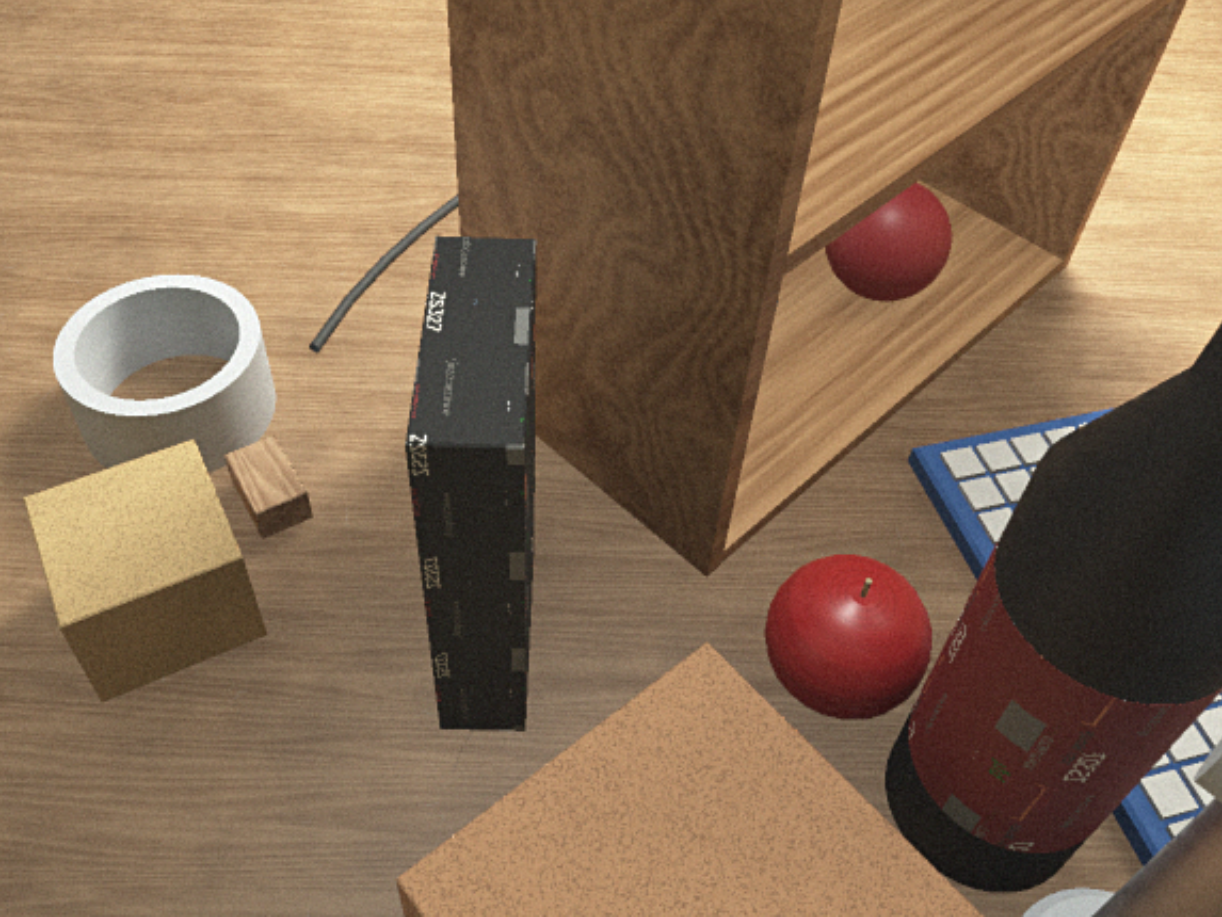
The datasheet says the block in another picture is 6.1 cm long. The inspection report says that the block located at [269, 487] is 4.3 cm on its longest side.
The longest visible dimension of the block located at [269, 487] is 4.3 cm.
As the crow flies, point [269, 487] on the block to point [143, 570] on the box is 8.8 cm.
